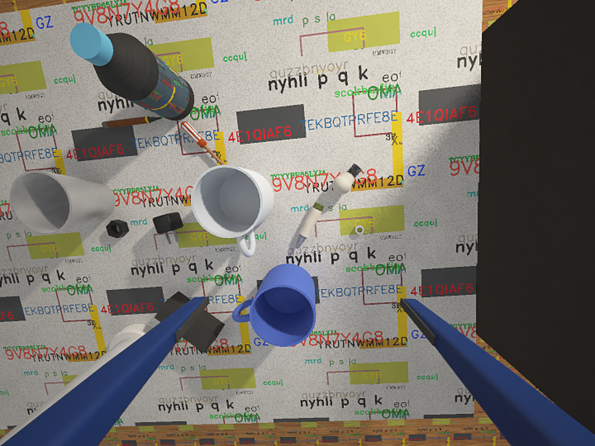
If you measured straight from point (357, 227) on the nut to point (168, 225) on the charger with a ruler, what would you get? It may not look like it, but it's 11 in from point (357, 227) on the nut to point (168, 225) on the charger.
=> 11 in
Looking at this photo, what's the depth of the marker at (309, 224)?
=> 13.9 in
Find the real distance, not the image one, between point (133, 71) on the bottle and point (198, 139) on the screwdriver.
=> 4.3 in
